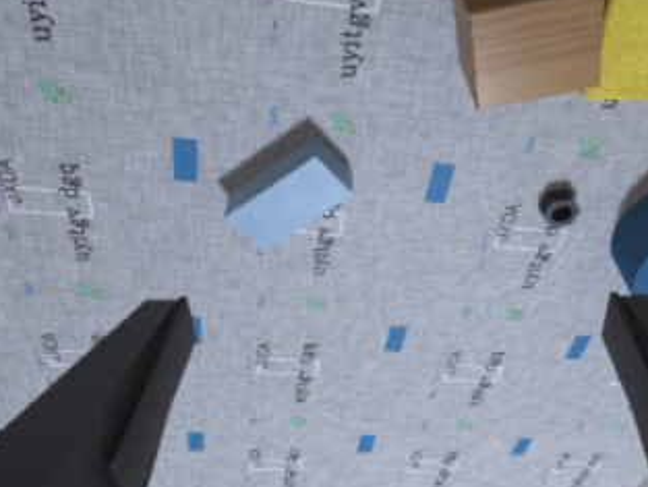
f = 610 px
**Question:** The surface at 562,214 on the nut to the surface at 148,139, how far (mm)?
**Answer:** roughly 304 millimeters

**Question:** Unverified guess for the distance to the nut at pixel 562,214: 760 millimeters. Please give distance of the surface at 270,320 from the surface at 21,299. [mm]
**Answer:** 196 millimeters

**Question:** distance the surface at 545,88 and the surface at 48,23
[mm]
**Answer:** Somewhere around 286 millimeters.

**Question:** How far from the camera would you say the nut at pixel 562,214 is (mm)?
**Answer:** Its depth is about 454 millimeters.

